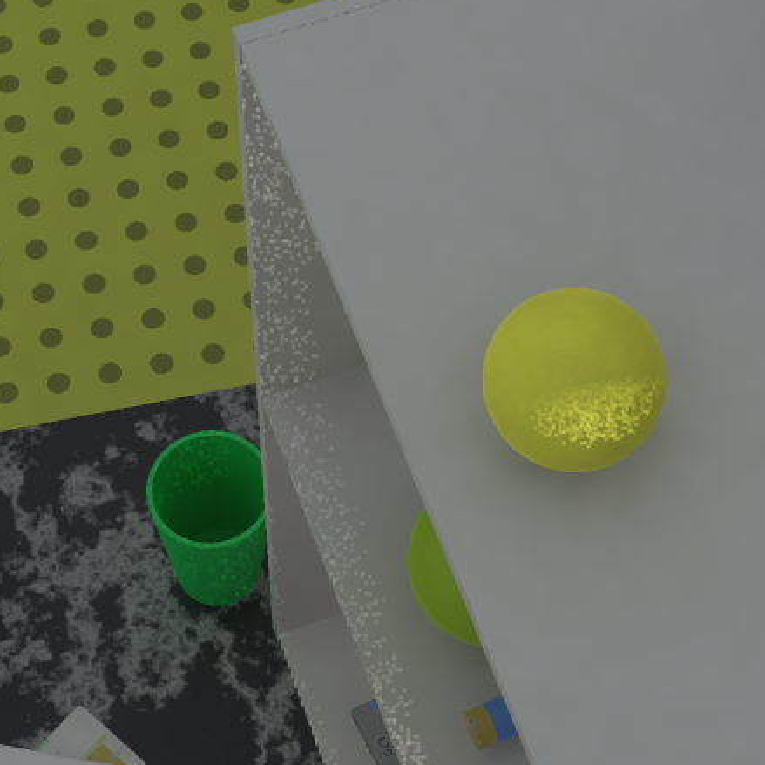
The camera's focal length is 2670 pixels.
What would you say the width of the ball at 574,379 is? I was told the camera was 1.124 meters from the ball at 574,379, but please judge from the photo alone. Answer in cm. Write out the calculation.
Distance from the camera ≈ 90.8 cm
Opposite edges: (483, 379), (666, 379)
Size in pixels = 666 − 483 = 183 px
Actual size = distance from the camera × size in pixels ÷ focal length = 90.8 × 183 ÷ 2670 = 6.2 cm
